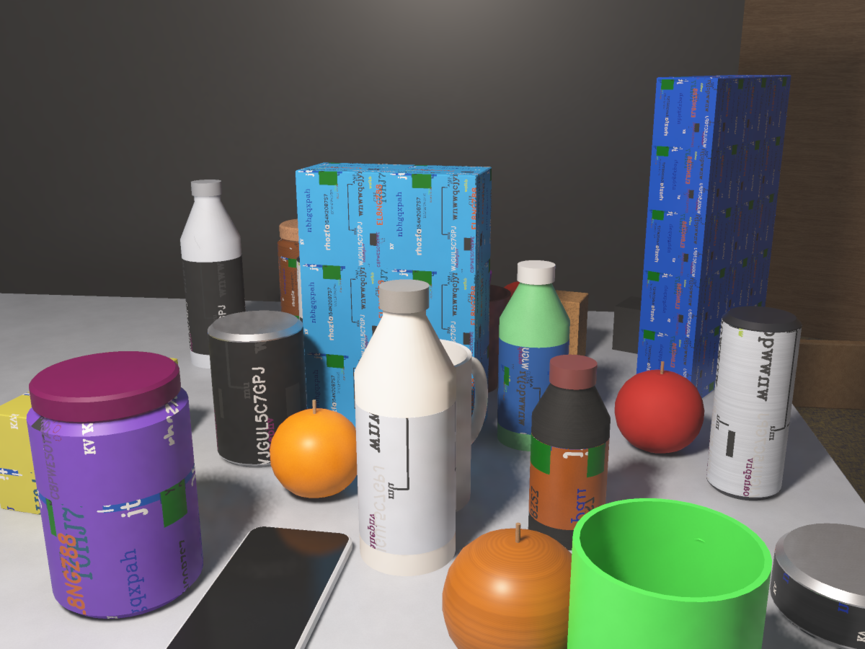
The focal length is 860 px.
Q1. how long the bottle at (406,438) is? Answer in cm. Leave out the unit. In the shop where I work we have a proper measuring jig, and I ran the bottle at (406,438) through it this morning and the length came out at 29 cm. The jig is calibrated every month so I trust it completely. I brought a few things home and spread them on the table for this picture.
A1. 29

